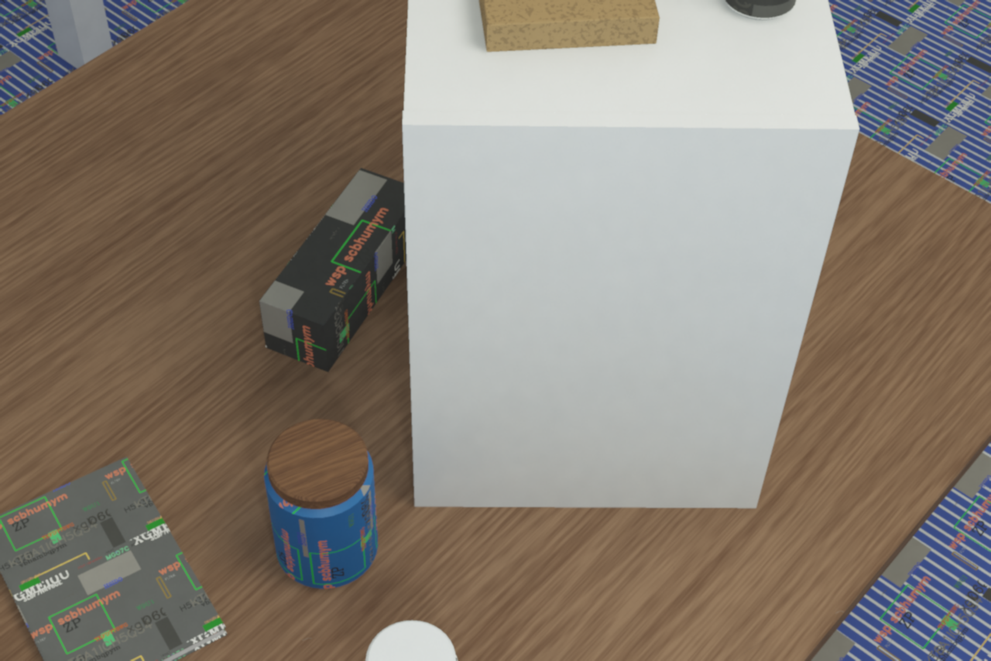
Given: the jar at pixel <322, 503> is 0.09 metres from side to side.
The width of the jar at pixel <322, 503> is 0.09 metres.
